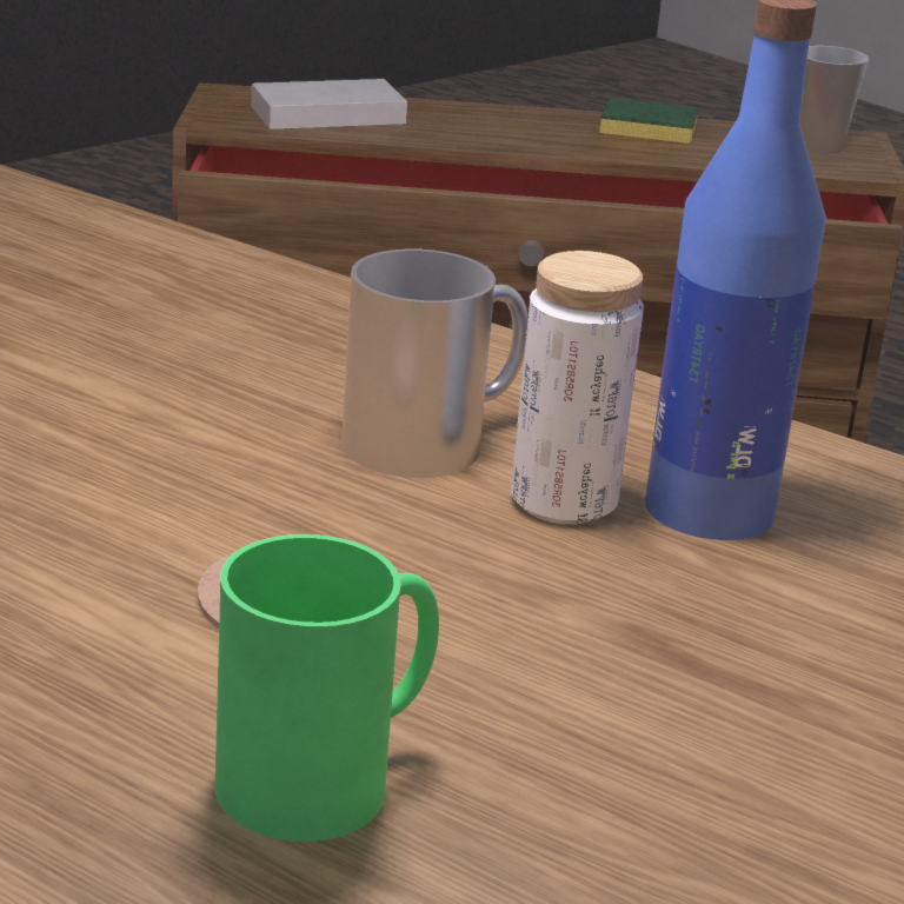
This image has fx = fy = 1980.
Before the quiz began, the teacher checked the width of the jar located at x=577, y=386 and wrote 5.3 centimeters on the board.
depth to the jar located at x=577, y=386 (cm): 95.3
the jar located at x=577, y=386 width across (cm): 5.3
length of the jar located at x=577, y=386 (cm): 13.5
